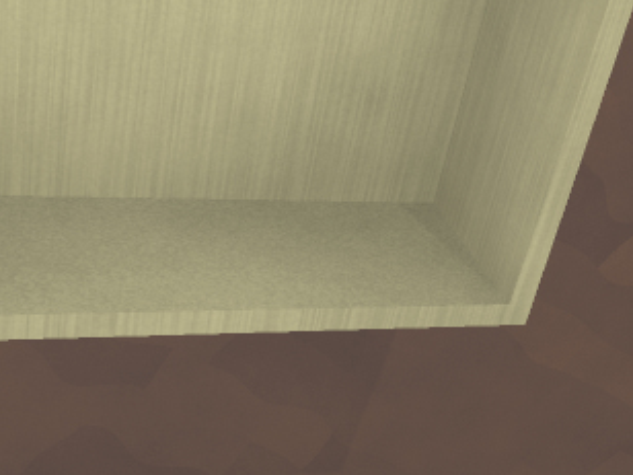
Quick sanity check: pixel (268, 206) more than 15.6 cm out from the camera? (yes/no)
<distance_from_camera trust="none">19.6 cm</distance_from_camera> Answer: yes
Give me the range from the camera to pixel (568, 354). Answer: ~27.8 cm
